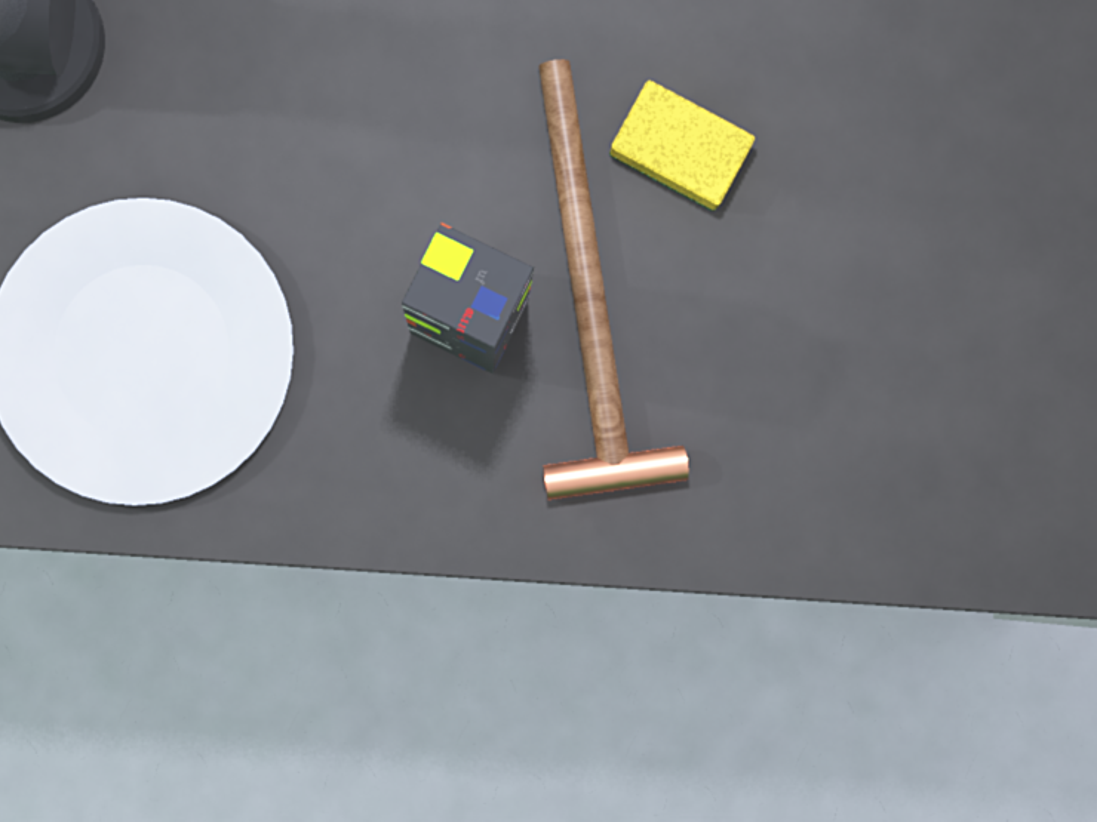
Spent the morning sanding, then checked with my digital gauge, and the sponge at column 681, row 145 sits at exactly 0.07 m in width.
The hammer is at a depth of 1.85 m.
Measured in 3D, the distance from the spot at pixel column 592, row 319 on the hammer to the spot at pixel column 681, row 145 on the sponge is 0.16 m.
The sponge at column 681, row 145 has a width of 0.07 m.
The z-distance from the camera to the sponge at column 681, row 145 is 1.86 m.
